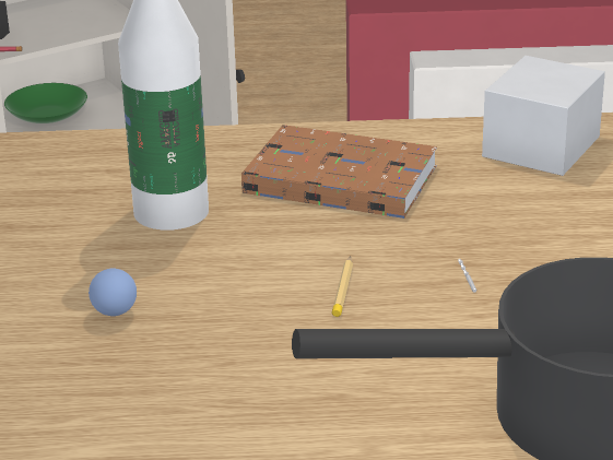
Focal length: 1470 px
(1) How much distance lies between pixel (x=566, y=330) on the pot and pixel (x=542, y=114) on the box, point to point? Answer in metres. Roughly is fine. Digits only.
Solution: 0.3
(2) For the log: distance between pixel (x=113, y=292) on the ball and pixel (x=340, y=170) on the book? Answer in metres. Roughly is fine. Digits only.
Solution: 0.3
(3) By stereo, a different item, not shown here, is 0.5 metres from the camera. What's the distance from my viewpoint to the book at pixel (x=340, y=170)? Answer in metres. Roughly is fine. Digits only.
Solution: 1.5
